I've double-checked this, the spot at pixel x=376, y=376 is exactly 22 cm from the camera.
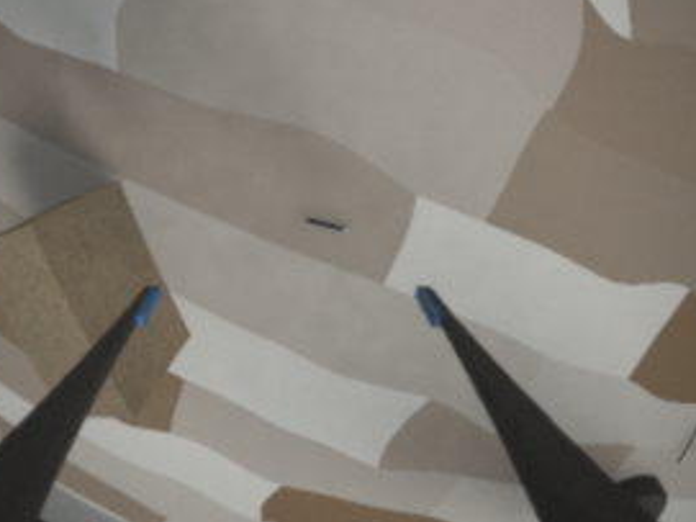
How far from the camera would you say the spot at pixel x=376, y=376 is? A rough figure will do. 22 cm
